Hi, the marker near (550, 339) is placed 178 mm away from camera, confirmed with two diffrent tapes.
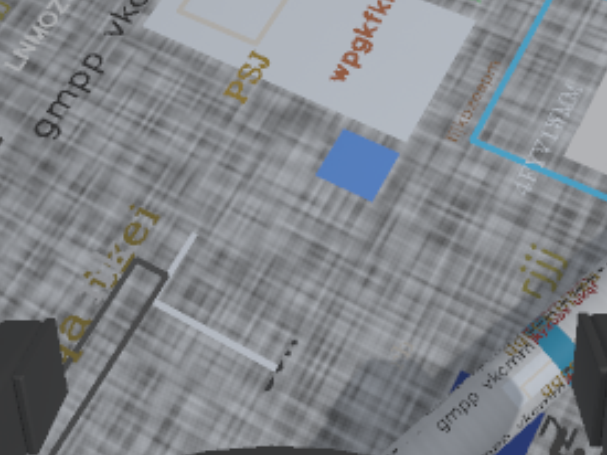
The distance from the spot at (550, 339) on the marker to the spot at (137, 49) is 128 mm.
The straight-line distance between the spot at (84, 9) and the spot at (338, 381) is 121 mm.
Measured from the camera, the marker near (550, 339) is 178 mm away.
